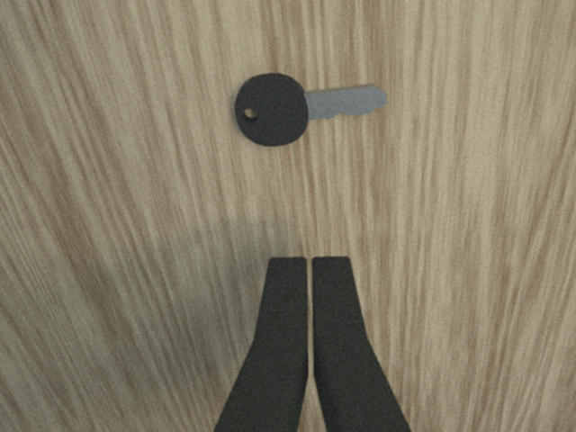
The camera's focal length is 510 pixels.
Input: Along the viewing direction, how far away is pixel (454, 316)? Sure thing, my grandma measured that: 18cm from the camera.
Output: 18cm
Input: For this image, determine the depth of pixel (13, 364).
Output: around 20.7cm
